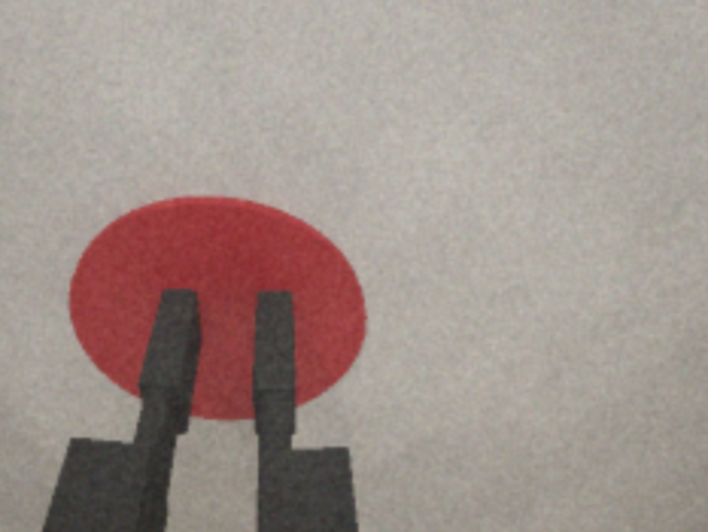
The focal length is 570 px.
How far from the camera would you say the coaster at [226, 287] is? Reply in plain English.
15.3 centimetres.
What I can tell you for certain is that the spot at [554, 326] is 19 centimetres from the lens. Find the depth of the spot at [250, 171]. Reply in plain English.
13.8 centimetres from the camera.
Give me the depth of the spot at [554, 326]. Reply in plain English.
It's 19 centimetres, as stated.
